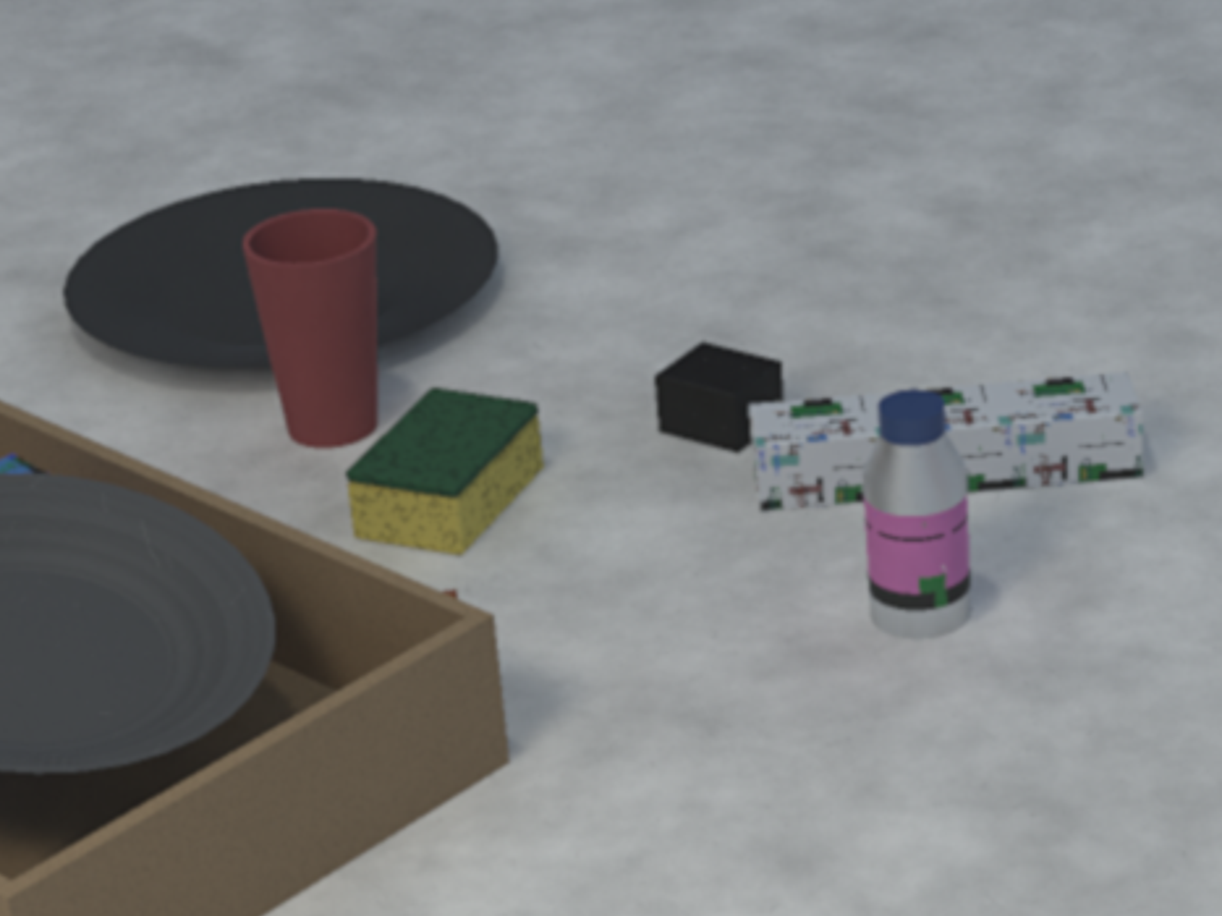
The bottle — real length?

Along its longest axis, the bottle measures 0.11 m.

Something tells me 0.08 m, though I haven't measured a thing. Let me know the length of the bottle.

The overall length of the bottle works out to 0.11 m.

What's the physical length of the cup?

The overall length of the cup works out to 0.12 m.

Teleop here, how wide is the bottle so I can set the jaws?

Width-wise, the bottle comes in at 0.05 m.

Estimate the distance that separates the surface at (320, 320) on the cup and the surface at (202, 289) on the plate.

The vector from the surface at (320, 320) on the cup to the surface at (202, 289) on the plate has a length of 0.22 m.

